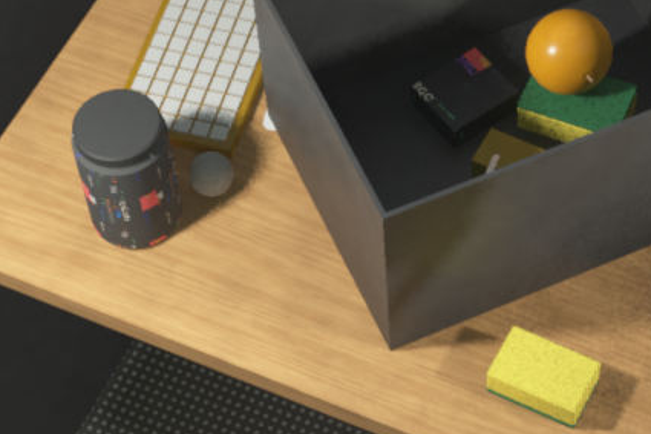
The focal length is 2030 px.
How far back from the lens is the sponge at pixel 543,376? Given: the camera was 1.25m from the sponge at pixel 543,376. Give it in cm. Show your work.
Depth = 125.0 cm (as stated)
No estimate is needed, so the answer is 125.0 cm.
